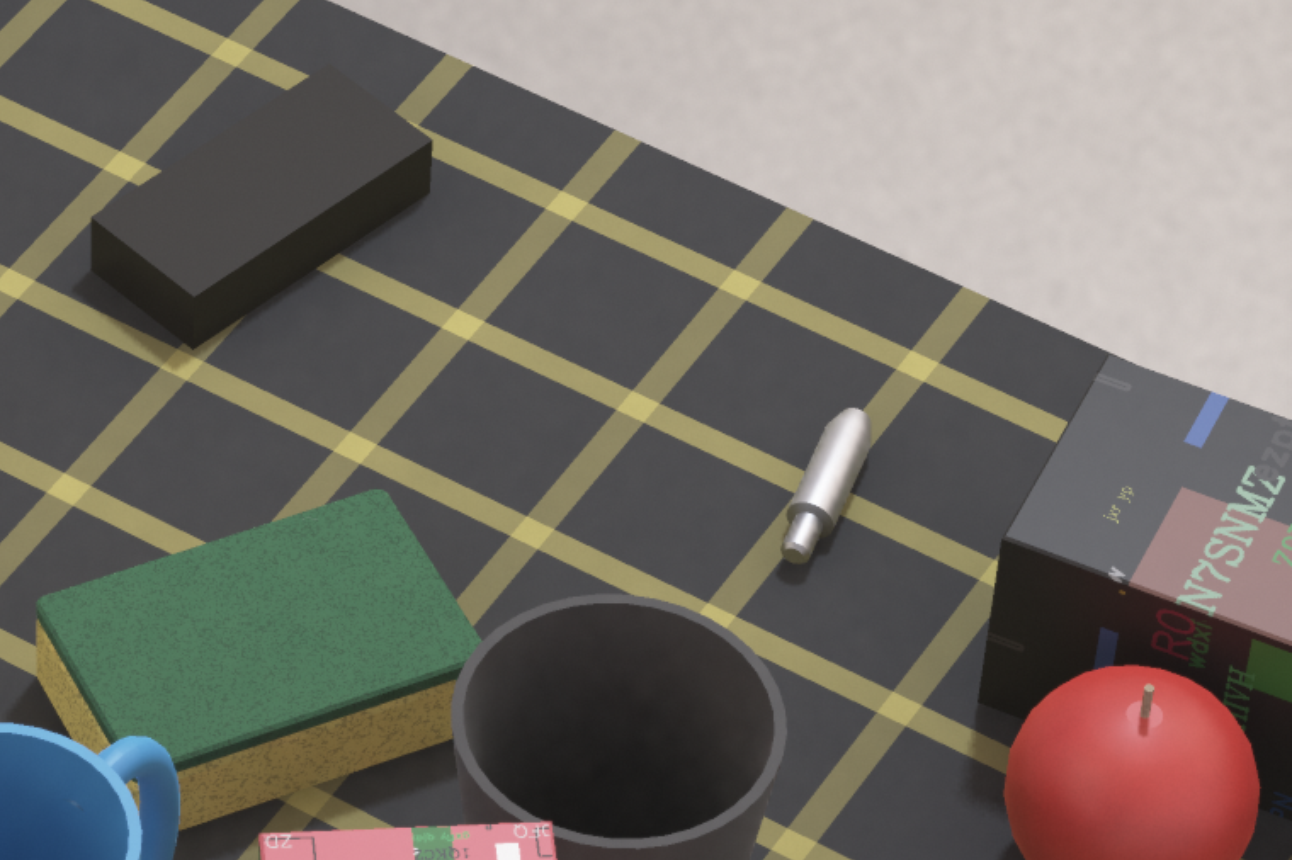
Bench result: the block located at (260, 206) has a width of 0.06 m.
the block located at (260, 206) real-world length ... 0.12 m.
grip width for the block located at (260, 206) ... 0.06 m.
